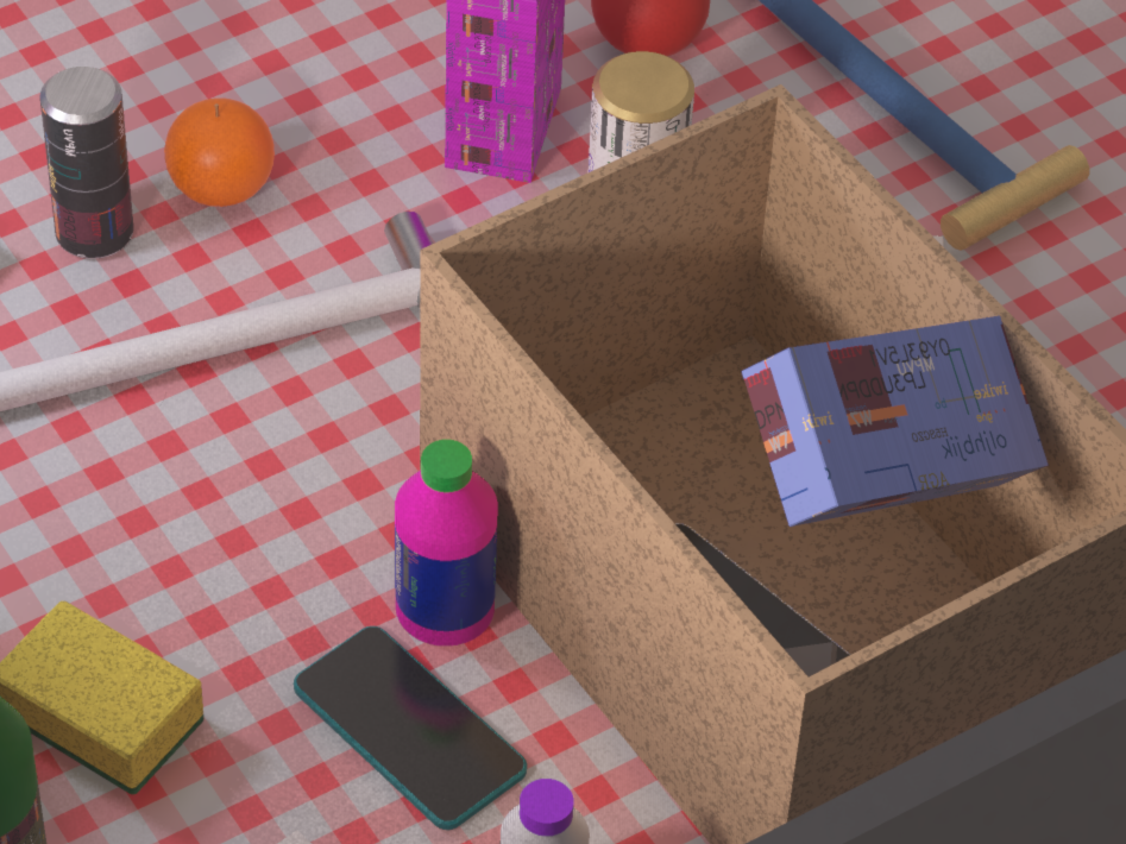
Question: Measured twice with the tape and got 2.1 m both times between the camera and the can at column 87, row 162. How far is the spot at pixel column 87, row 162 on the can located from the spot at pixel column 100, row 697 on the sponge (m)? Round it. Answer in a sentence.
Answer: The spot at pixel column 87, row 162 on the can and the spot at pixel column 100, row 697 on the sponge are 0.4 m apart.

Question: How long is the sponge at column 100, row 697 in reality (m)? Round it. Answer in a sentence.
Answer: The overall length of the sponge at column 100, row 697 works out to 0.1 m.

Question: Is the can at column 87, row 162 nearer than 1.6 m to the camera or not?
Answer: No

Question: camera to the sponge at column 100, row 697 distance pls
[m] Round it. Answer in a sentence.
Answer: In camera coordinates, the sponge at column 100, row 697 has a depth of 1.9 m.

